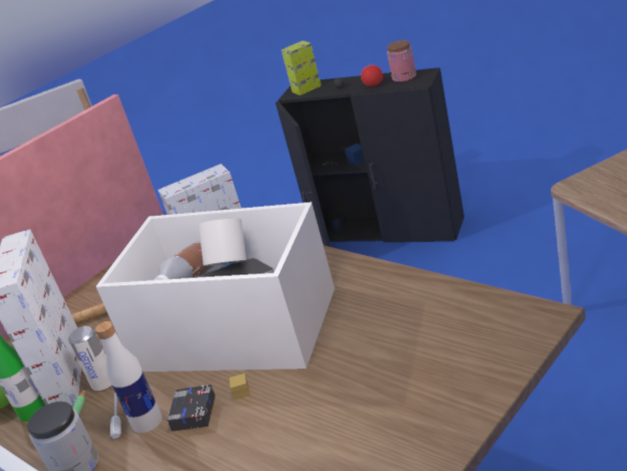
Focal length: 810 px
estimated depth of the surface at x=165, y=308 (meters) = 1.57
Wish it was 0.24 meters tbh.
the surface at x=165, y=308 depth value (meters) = 1.57
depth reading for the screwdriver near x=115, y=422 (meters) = 1.54
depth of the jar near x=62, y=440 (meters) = 1.4
